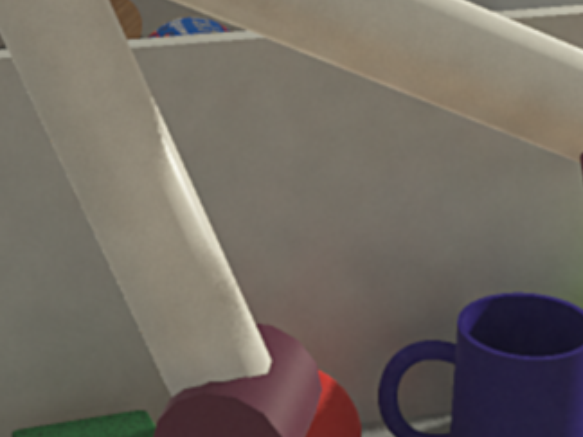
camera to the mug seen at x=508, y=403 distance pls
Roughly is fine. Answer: 100 centimeters.
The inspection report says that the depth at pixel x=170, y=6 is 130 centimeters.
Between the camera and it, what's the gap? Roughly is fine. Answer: 130 centimeters.
